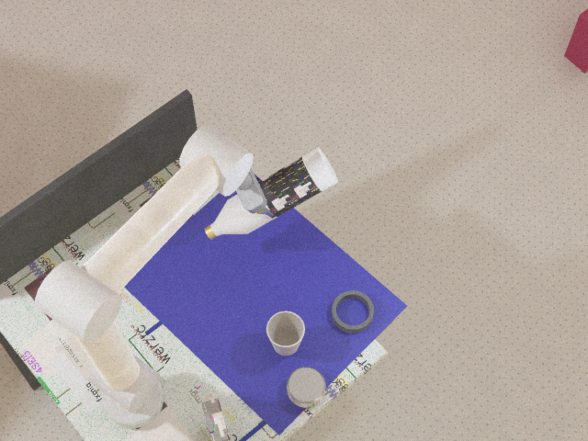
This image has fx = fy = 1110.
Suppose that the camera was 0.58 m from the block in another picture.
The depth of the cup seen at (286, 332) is 2.51 m.
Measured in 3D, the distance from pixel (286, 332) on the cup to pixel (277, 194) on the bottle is 0.33 m.
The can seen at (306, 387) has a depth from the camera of 2.42 m.
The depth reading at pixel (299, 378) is 2.43 m.
